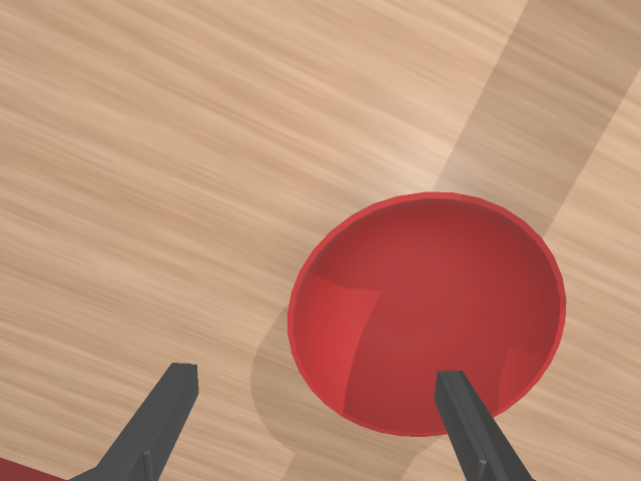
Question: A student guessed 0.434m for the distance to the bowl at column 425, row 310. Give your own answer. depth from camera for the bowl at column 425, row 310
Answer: 0.249m

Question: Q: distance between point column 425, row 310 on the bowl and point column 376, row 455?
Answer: 0.126m

